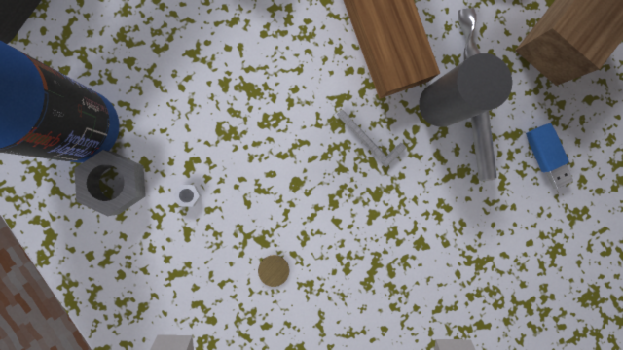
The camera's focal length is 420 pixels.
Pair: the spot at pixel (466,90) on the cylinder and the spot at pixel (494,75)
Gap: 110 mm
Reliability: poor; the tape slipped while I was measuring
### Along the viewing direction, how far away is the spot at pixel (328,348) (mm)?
Roughly 257 mm.

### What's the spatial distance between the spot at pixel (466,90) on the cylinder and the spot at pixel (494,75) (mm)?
Roughly 17 mm.

